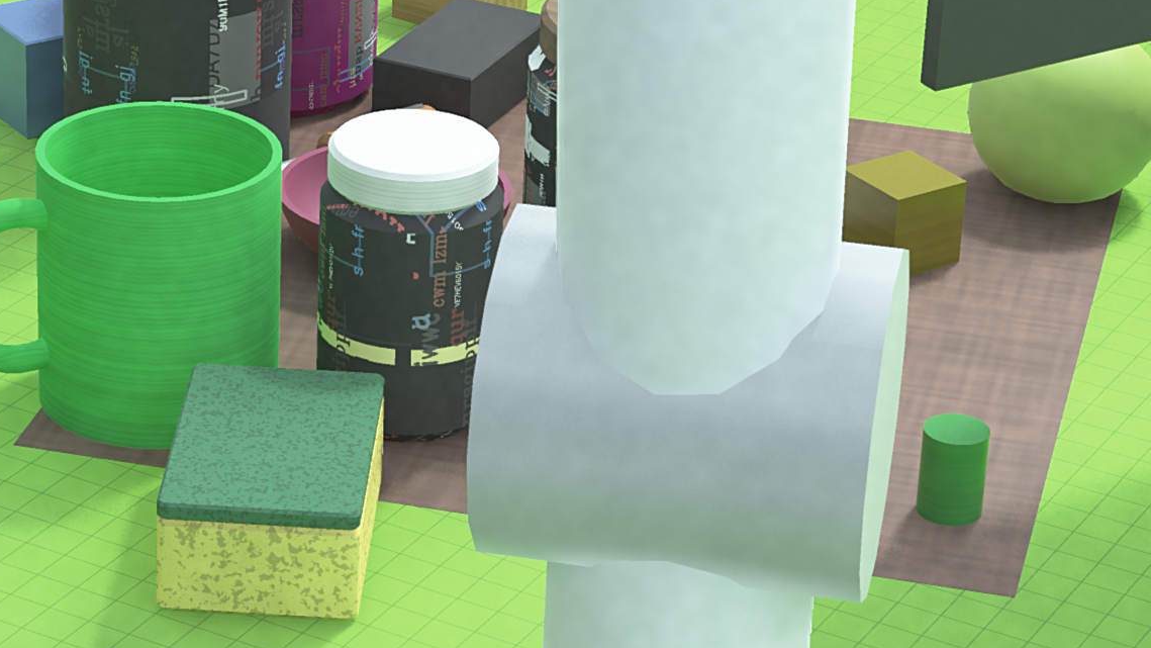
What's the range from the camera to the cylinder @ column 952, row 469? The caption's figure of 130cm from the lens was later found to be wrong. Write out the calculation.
Actual size ≈ 2.2 cm
Endpoints: (920, 466), (985, 473)
Apparent size = √((985 − 920)² + (473 − 466)²) = 65 px
Focal length ≈ 4080 px
Distance from the camera = focal length × actual size ÷ apparent size = 4080 × 2.2 ÷ 65 = 138.1 cm
